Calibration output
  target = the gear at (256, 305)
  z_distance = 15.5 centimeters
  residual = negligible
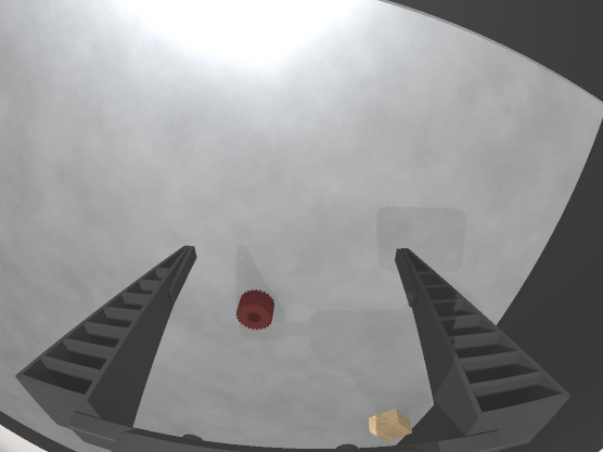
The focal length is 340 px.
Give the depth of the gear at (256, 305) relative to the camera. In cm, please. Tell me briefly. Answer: 15.5 centimeters.
